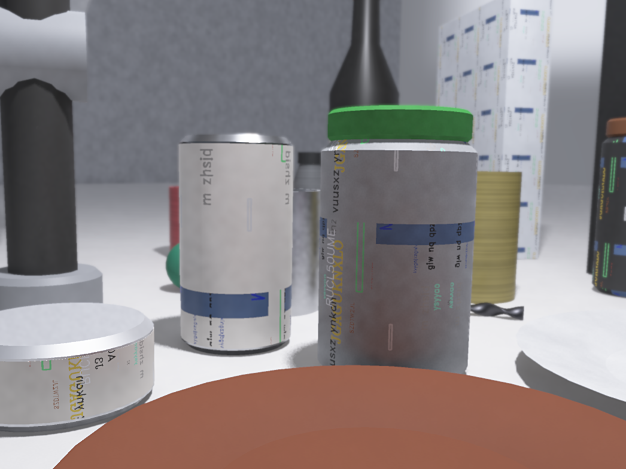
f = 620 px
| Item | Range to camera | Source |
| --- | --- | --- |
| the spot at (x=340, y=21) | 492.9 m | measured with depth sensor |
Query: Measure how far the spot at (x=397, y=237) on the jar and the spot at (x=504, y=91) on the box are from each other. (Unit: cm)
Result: 49.9 cm
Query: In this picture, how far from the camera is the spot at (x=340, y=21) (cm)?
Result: About 492.9 cm, going by the photo. Is 492.9 m a typo?
